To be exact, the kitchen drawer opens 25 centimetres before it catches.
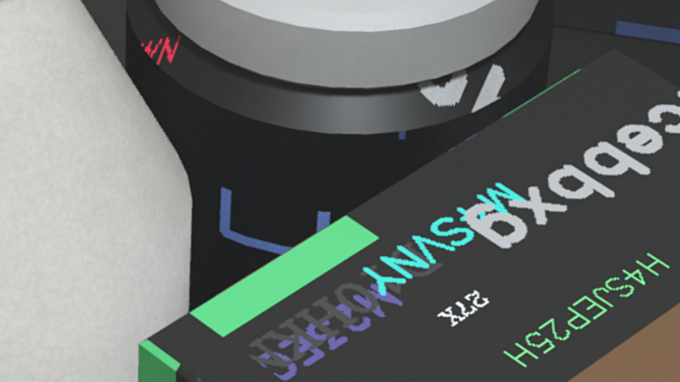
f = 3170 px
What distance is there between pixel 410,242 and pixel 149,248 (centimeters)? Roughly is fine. 4 centimetres
